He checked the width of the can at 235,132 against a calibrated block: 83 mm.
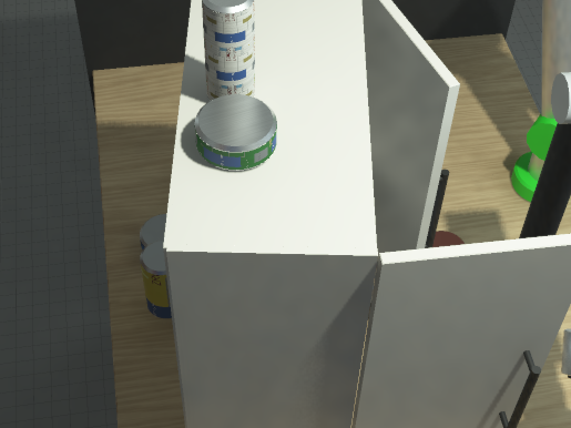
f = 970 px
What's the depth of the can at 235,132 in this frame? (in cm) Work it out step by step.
Physical span = 8.3 cm (from the question)
Edge pixels: (195, 132), (276, 132)
Apparent span = 276 - 195 = 81 px
Depth = focal length × physical span / apparent span = 970 × 8.3 / 81 = 99.4 cm
